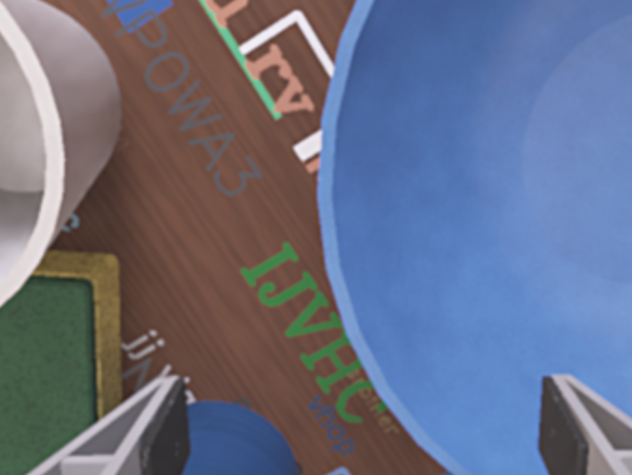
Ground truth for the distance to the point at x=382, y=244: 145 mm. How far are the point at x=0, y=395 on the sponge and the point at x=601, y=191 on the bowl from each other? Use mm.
132 millimetres
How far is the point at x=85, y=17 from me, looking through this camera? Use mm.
161 millimetres
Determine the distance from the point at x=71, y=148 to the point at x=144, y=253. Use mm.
63 millimetres
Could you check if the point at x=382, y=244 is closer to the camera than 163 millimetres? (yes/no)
Yes
